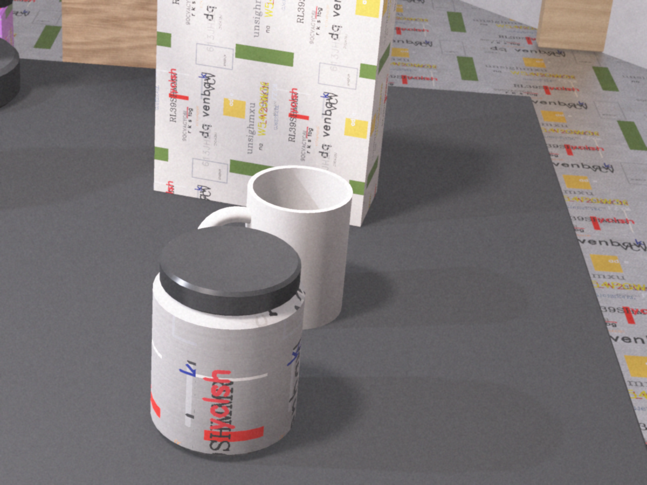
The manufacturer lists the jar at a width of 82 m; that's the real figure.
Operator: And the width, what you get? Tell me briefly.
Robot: 82 m can't be right. It looks like about 82mm.
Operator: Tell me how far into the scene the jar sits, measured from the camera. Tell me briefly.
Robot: Approximately 720mm.
